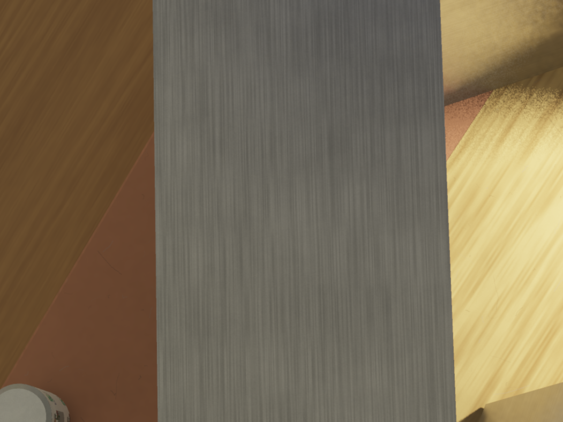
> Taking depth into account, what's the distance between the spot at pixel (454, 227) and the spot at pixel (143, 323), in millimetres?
285mm
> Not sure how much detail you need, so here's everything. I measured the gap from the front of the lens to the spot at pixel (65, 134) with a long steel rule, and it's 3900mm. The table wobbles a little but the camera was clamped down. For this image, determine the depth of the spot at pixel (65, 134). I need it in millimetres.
3900mm
